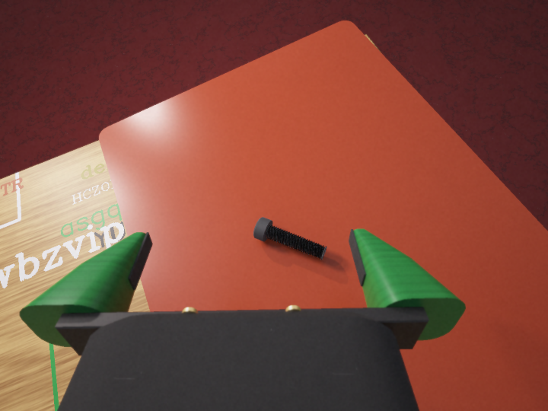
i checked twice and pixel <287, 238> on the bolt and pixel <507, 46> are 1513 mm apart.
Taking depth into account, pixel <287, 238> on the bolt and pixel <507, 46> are 1513 mm apart.
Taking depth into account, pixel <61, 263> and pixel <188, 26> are 1570 mm apart.
